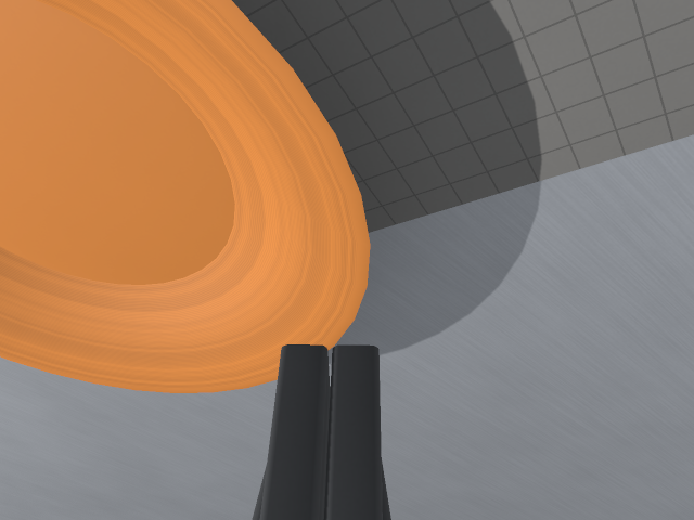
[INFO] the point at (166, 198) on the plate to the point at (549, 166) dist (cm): 10.1
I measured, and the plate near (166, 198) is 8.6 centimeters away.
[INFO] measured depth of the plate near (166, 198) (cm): 8.6
